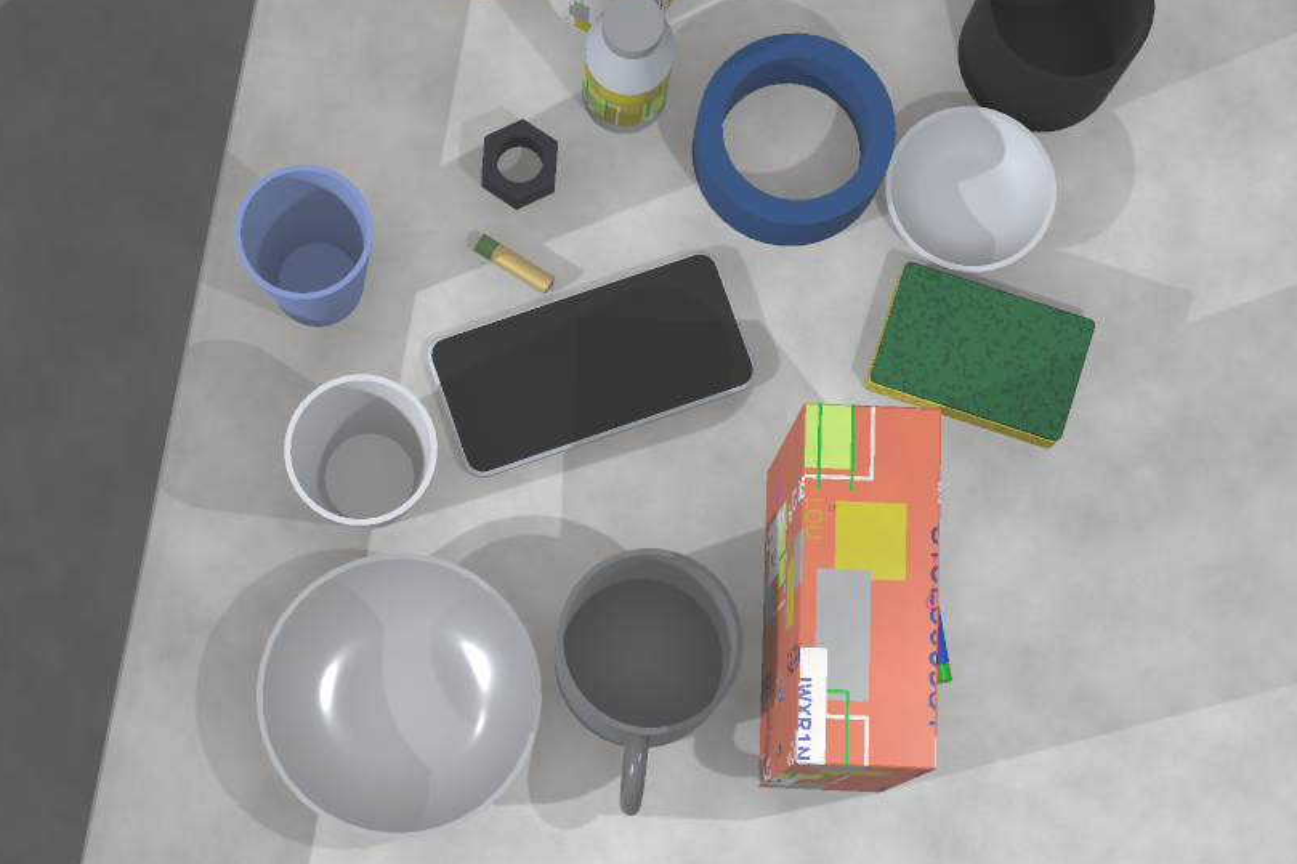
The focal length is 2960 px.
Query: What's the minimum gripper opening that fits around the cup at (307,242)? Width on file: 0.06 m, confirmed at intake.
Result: 0.06 m
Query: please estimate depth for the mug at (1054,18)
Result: 1.26 m
